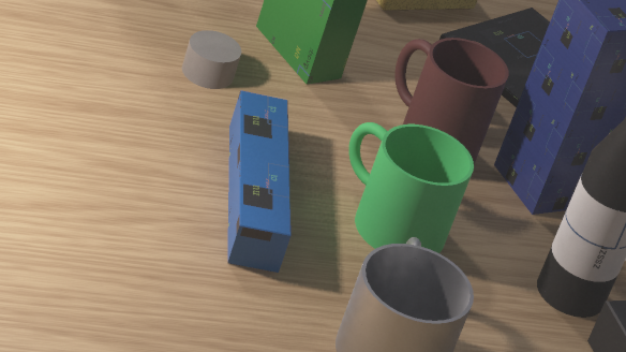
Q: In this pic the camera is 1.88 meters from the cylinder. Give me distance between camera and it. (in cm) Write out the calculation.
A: Depth ≈ 188.0 cm (your figure)
Answer: 188.0 cm
